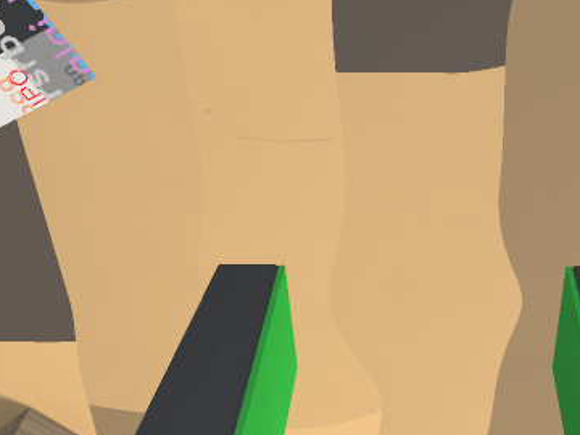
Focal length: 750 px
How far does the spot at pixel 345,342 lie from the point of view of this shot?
295 millimetres
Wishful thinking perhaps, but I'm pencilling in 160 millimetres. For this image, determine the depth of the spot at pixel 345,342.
295 millimetres
